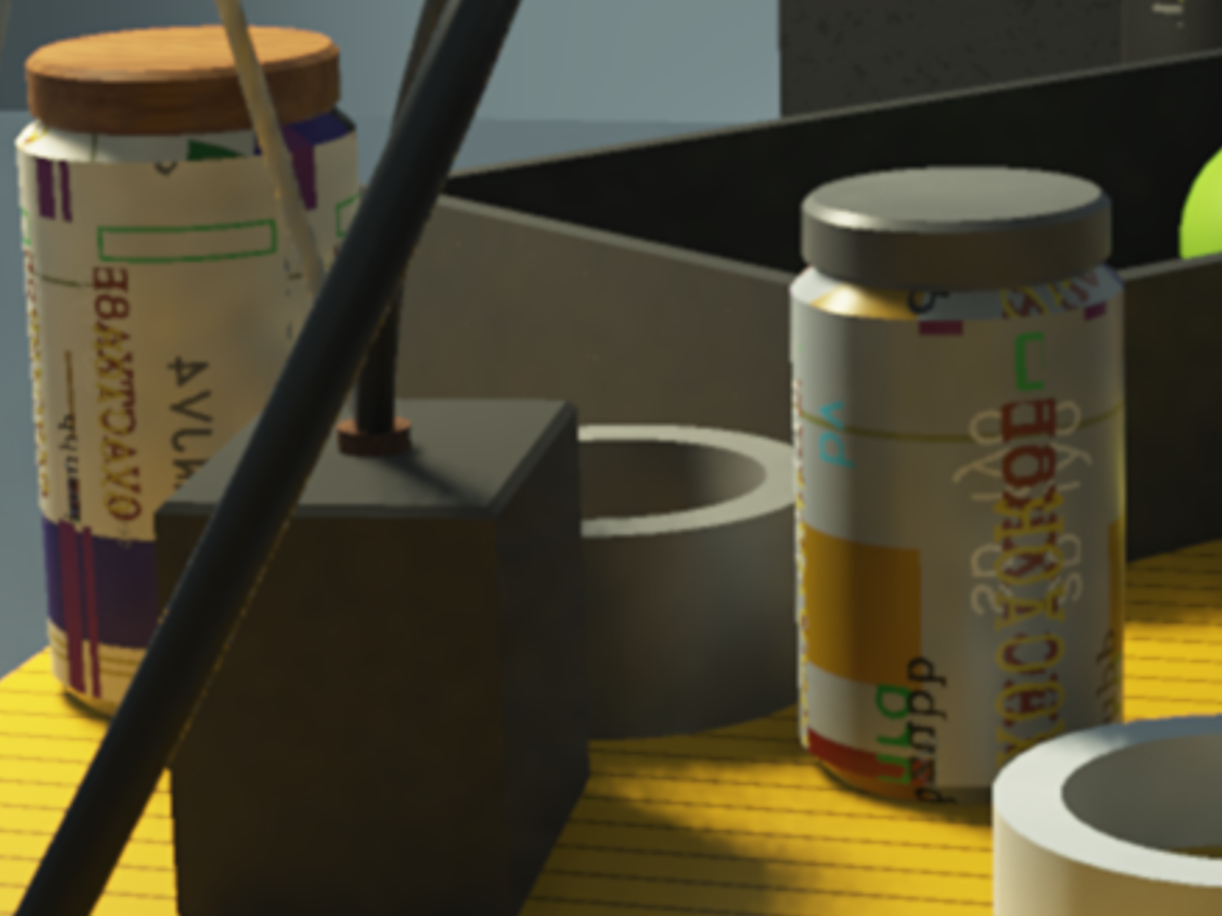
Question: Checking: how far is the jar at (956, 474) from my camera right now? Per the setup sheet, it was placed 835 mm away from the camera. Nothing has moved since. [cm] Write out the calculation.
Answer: Distance from the camera = 83.5 cm (as stated)
There's nothing to calculate: the depth is 83.5 cm.
